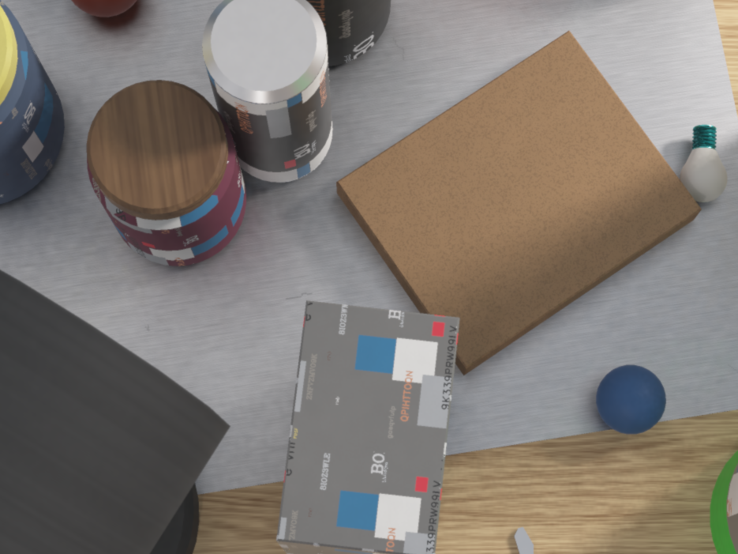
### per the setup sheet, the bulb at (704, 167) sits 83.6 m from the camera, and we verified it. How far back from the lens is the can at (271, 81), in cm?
Approximately 72.8 centimetres.

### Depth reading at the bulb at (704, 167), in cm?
Roughly 83.6 centimetres. The 83.6 m figure must have the wrong number or unit.

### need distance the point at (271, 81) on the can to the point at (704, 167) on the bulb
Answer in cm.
That's roughly 23.3 centimetres.

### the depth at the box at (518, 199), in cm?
The camera is 83.3 centimetres from the box at (518, 199).

